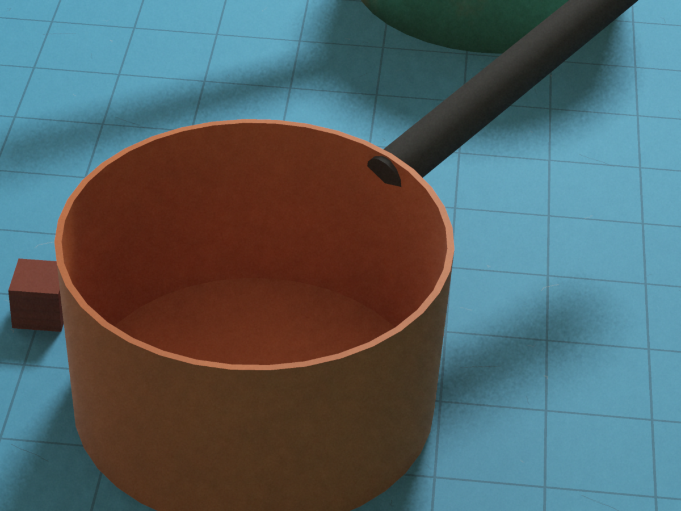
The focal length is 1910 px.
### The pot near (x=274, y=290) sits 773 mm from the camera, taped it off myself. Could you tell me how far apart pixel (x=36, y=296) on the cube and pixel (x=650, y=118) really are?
305 mm.

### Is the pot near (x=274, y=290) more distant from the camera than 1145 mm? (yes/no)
No.

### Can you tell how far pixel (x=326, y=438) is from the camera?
654 mm.

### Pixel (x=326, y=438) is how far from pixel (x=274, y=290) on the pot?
131 mm.

